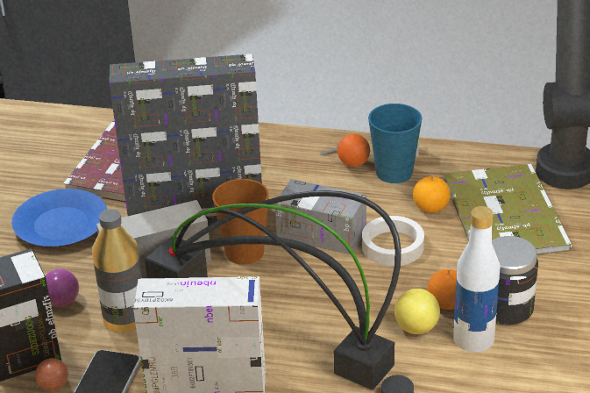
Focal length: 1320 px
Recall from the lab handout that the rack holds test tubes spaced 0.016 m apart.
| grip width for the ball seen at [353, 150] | 0.05 m. |
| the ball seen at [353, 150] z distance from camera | 2.25 m. |
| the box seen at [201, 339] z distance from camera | 1.76 m. |
